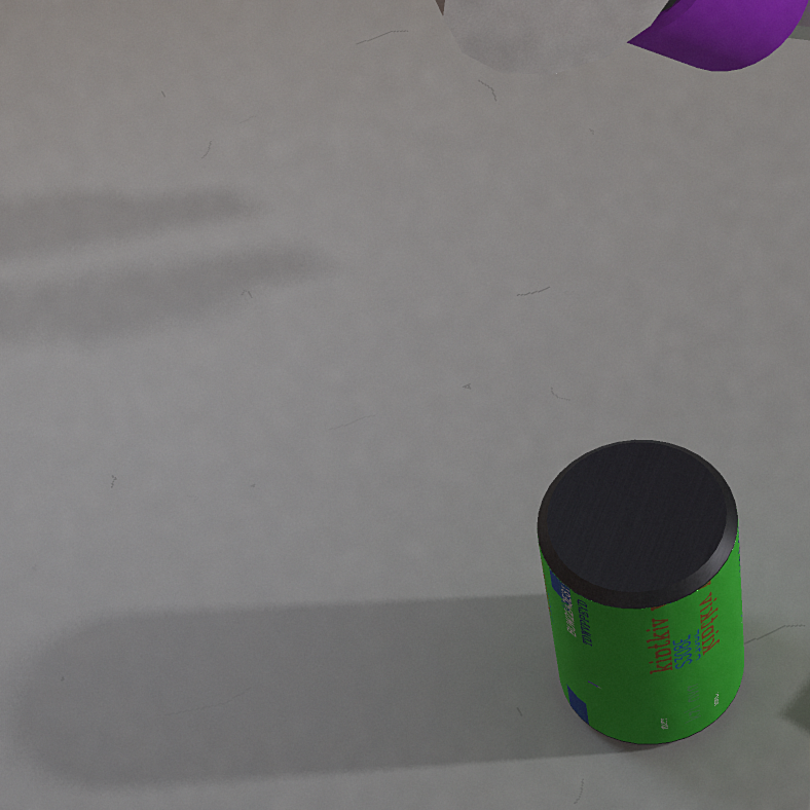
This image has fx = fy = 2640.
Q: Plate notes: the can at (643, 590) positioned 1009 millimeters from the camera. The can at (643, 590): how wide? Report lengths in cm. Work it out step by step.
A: Depth = 100.9 cm, as given
Edge pixels: (548, 605), (740, 578)
Apparent size = √((740 - 548)² + (605 - 578)²) = 194 px
True size = depth · apparent size / focal length = 100.9 · 194 / 2640 = 7.4 cm
